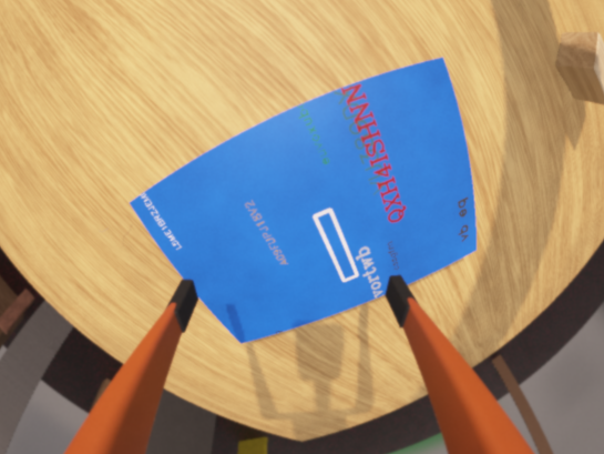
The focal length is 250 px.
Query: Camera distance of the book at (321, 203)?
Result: 4.6 inches
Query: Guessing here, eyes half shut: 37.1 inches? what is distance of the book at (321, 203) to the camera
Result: 4.6 inches
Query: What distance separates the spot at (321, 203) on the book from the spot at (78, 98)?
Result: 6 inches
